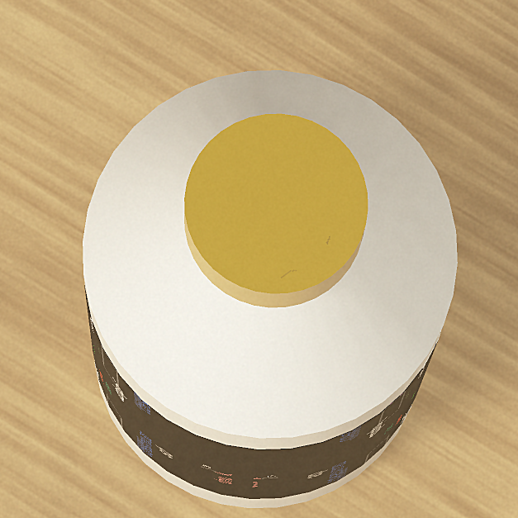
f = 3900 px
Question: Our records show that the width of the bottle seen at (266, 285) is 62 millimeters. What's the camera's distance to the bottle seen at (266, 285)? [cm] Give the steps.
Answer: Physical size = 6.2 cm, as given
Edge pixels: (85, 229), (436, 345)
Size in the image = √((436 − 85)² + (345 − 229)²) = 370 px
Depth = focal length × physical size / size in the image = 3900 × 6.2 / 370 = 65.4 cm
